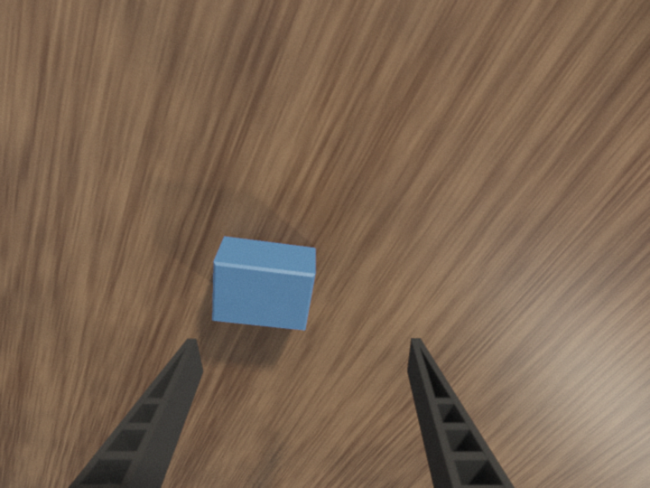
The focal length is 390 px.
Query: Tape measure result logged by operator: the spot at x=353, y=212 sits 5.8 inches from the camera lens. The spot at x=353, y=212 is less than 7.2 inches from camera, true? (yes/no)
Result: Yes.
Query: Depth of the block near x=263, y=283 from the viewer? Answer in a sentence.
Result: The depth is 5.4 inches.
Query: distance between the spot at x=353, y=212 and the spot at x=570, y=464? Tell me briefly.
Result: Straight line: 8.6 inches.
